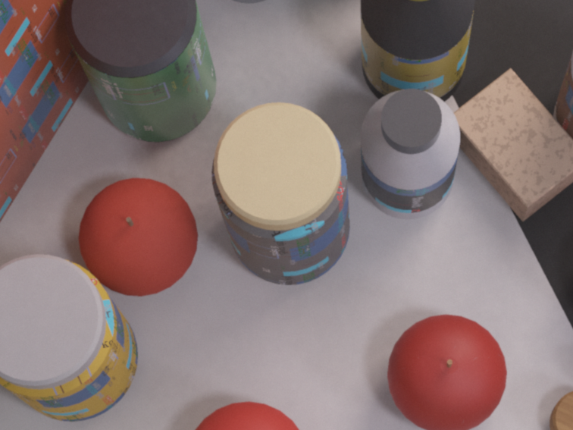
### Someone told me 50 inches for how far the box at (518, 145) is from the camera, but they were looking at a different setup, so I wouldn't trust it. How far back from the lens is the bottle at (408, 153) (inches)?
~35.4 inches

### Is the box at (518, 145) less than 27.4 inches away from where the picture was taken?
no

